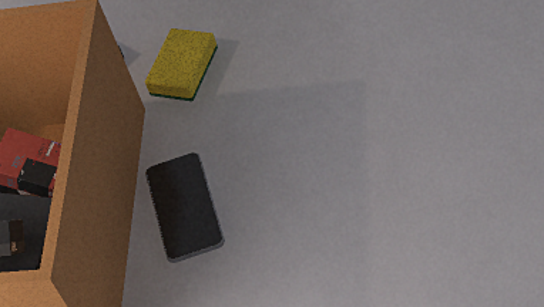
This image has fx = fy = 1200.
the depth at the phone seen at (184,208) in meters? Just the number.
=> 1.51
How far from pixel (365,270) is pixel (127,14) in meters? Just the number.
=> 0.58
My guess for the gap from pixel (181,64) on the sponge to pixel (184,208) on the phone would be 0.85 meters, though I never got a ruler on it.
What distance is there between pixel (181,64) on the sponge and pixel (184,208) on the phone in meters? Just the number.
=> 0.22
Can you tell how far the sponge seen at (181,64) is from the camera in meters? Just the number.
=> 1.63
